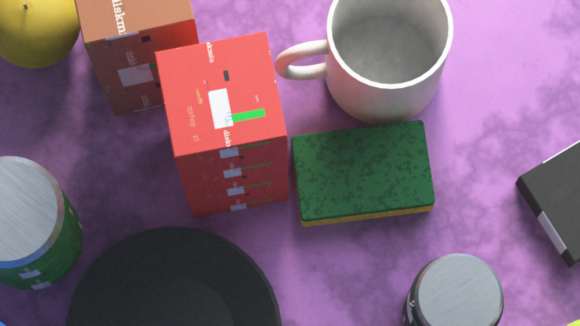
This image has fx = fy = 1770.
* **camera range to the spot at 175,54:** 107cm
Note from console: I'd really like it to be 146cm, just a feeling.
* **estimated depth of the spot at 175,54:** 107cm
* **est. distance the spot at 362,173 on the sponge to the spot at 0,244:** 26cm
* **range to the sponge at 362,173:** 123cm
